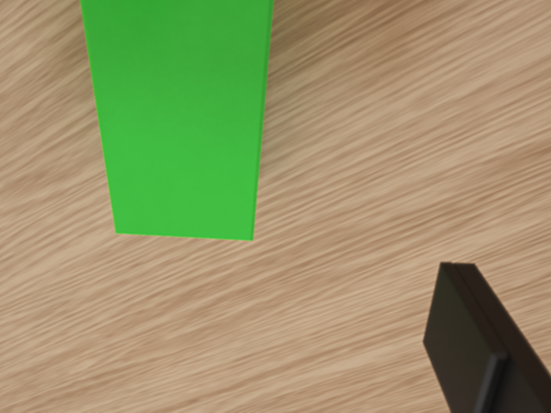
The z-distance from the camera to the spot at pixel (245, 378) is 27 centimetres.
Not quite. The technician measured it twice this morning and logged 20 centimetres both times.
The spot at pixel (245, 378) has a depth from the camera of 20 centimetres.
